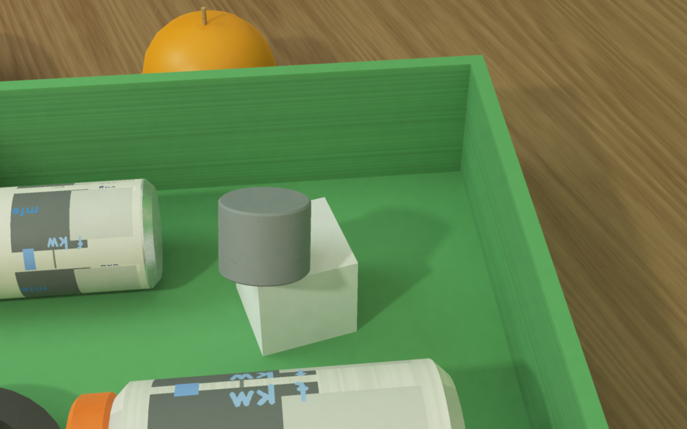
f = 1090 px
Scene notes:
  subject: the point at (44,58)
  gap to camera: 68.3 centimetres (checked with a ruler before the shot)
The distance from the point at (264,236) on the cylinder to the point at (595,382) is 17.1 centimetres.
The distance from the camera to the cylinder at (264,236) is 44.4 centimetres.
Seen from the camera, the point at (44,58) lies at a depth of 68.3 centimetres.
